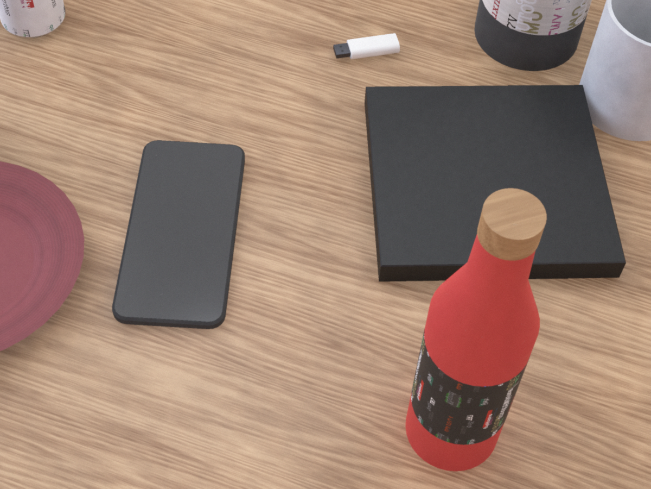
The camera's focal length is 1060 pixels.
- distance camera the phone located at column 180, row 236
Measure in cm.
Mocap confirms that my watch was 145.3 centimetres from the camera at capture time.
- approximately 75.4 centimetres
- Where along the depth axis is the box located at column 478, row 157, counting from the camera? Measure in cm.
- approximately 78.8 centimetres
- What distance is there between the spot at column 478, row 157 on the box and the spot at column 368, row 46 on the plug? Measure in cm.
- approximately 14.7 centimetres
